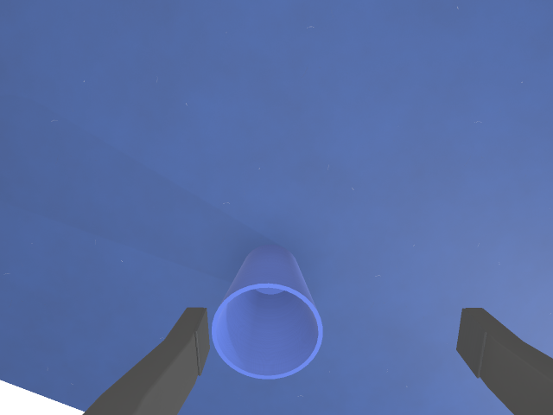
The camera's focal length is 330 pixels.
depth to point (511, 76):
0.256 meters.
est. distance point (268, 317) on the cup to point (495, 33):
0.283 meters.
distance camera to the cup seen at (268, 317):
0.276 meters.
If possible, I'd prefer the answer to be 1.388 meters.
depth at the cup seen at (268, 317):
0.276 meters.
